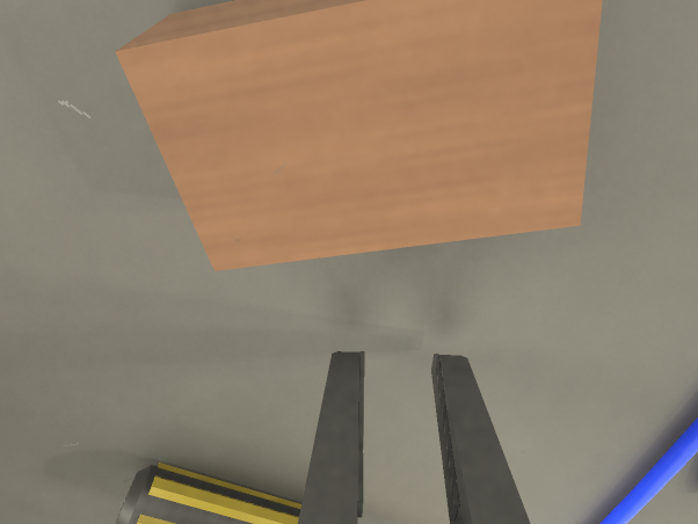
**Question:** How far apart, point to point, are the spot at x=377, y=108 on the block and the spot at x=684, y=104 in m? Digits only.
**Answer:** 0.053

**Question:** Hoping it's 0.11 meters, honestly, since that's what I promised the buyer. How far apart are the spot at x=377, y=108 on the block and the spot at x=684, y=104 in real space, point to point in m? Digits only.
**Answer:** 0.053

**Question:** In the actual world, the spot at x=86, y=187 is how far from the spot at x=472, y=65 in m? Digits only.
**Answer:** 0.074

